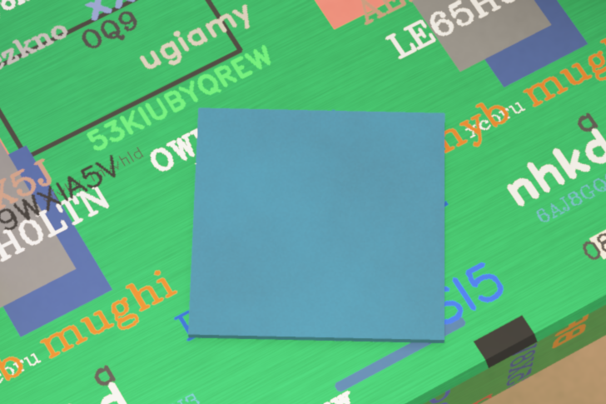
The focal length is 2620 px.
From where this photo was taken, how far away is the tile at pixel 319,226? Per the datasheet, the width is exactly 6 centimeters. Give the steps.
Actual span = 6.0 cm (as stated)
Opposite edges: (193, 222), (443, 228)
Apparent span = sqrt((443 - 193)**2 + (228 - 222)**2) = 250 px
Depth = focal length * actual span / apparent span = 2620 * 6.0 / 250 = 62.9 cm
